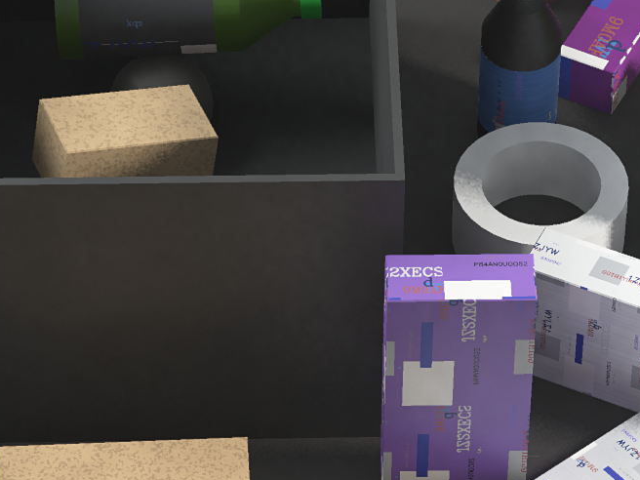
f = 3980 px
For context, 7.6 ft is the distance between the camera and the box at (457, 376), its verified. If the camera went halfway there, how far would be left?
3.8 ft
